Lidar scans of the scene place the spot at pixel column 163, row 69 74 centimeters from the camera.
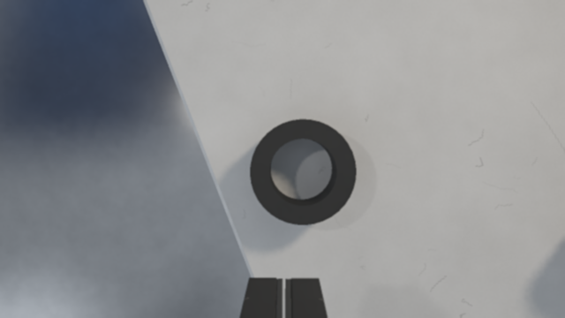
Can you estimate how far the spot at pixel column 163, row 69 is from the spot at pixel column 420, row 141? The distance from the spot at pixel column 420, row 141 to the spot at pixel column 163, row 69 is 67.1 centimeters.
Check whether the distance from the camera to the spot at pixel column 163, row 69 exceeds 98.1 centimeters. no
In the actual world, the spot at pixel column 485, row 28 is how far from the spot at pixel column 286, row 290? Measured point to point, the spot at pixel column 485, row 28 and the spot at pixel column 286, row 290 are 13.5 centimeters apart.
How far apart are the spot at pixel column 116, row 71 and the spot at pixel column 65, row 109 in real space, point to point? The distance from the spot at pixel column 116, row 71 to the spot at pixel column 65, row 109 is 12.7 centimeters.
